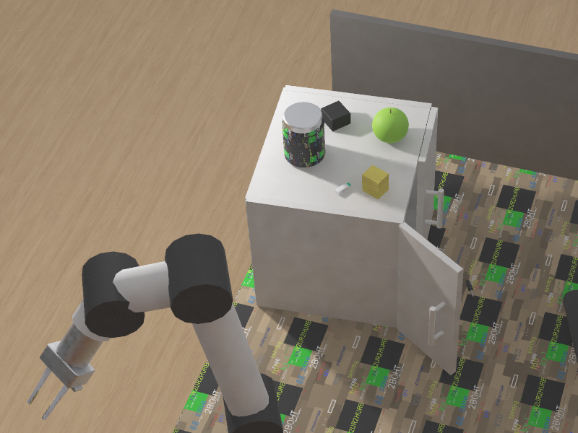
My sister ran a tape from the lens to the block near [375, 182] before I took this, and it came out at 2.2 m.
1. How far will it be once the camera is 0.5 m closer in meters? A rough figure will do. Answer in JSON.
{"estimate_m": 1.7}
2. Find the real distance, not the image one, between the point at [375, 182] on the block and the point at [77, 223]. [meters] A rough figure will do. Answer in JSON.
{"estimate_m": 1.5}
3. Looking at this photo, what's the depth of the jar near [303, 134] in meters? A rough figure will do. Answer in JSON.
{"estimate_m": 2.2}
